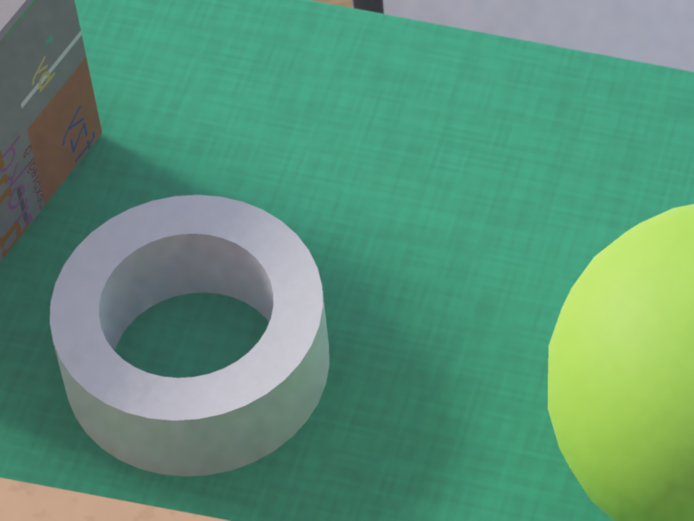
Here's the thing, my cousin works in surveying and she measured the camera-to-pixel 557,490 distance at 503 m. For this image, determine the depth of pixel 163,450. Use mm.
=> Somewhere near 503 millimetres.
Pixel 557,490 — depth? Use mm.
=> That 503 m doesn't fit this picture. I'd estimate 503 millimetres.
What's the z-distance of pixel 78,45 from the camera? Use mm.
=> I'd estimate 533 millimetres.
